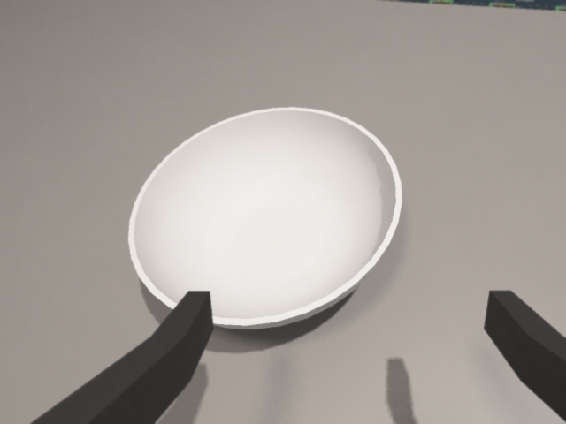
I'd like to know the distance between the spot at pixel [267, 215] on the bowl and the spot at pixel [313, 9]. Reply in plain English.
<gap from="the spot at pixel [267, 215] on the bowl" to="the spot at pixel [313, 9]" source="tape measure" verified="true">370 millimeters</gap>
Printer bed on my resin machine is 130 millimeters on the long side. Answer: 370 millimeters
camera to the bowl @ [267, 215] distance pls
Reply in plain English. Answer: The depth is 316 millimeters.
